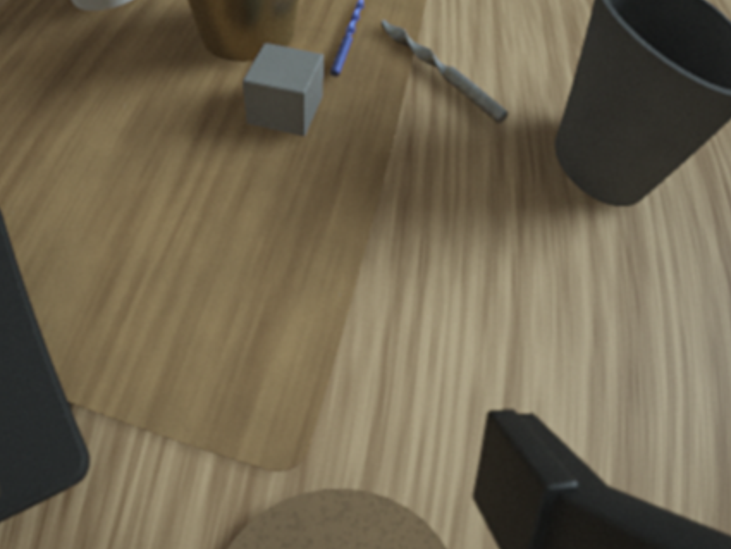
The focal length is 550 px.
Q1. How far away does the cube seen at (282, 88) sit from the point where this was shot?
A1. 24.4cm.

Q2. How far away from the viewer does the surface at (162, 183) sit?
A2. 24.9cm.

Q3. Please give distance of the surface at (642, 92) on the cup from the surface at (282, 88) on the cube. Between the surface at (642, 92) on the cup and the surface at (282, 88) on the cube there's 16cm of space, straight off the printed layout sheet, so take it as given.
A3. 16cm.

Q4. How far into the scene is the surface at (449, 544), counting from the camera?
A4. 19.2cm.

